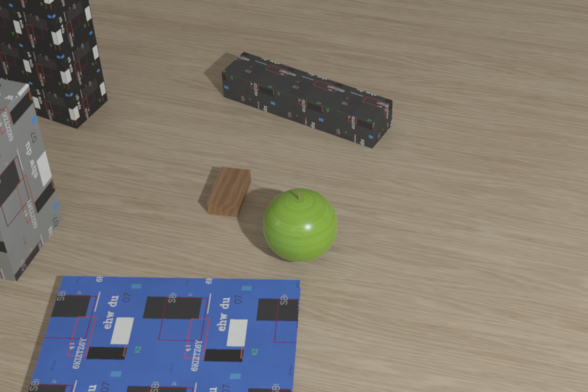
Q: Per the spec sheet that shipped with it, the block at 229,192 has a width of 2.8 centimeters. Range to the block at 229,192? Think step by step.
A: Actual size = 2.8 cm (given)
Endpoints: (213, 185), (245, 197)
Apparent size = √((245 − 213)² + (197 − 185)²) = 34 px
Focal length ≈ 1070 px
Distance from the camera = focal length × actual size ÷ apparent size = 1070 × 2.8 ÷ 34 = 88.1 cm
